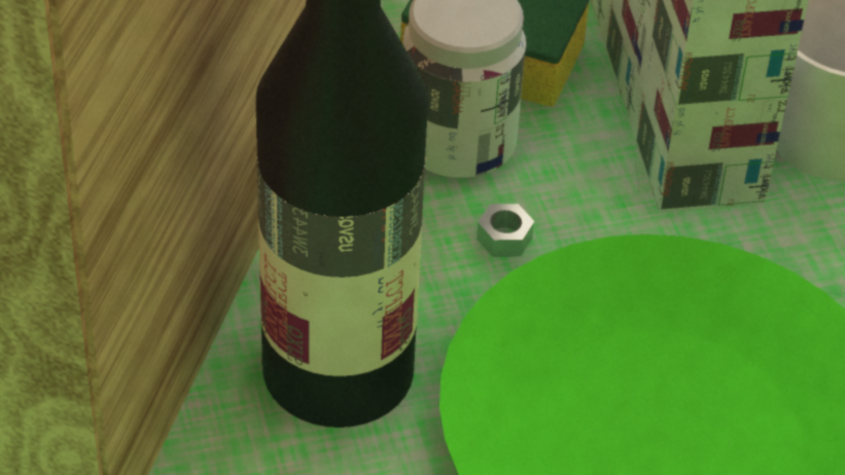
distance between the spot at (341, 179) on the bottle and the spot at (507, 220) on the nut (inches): 9.2
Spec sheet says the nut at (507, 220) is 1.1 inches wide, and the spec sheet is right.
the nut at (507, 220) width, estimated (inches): 1.1
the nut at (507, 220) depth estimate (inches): 43
